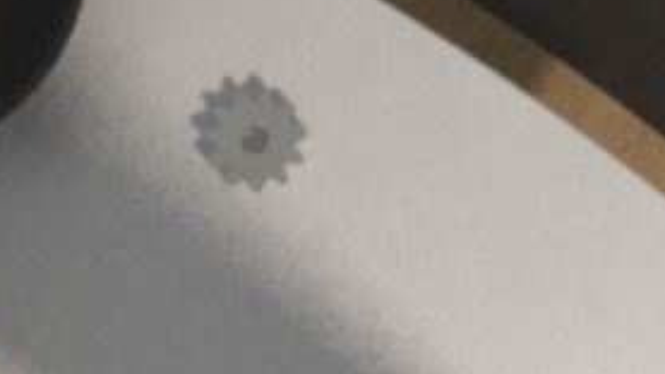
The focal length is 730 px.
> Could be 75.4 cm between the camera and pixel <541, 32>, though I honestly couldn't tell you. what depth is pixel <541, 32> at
89.3 cm
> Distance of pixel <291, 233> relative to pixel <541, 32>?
69.6 cm
